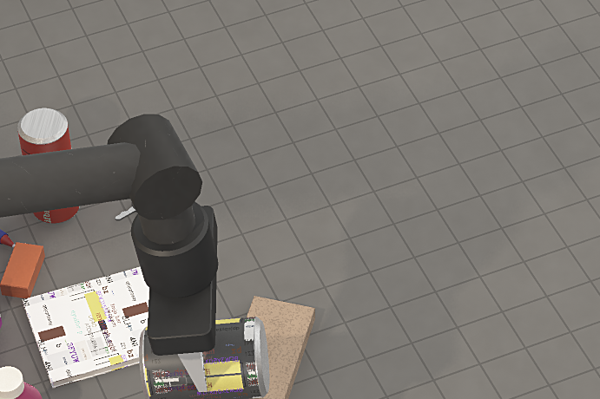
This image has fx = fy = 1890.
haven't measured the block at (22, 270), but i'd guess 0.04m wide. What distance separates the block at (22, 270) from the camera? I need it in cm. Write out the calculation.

Physical span ≈ 3.6 cm
Opposite edges: (7, 264), (38, 276)
Span in pixels = √((38 - 7)² + (276 - 264)²) = 33 px
Distance = focal length · physical span / span in pixels = 1890 · 3.6 / 33 = 206.2 cm
